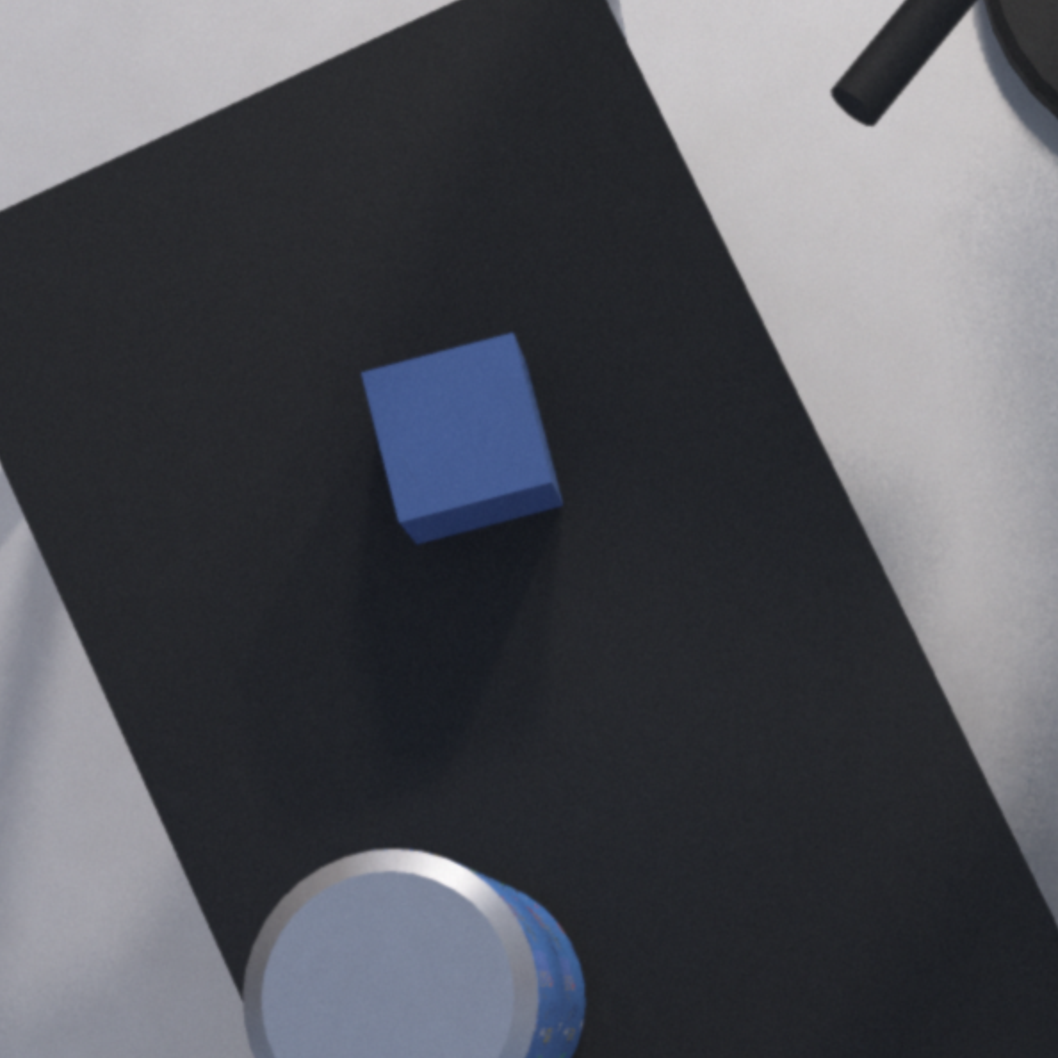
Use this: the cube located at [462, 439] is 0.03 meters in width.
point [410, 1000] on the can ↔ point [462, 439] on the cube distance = 0.14 meters
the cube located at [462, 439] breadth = 0.03 meters
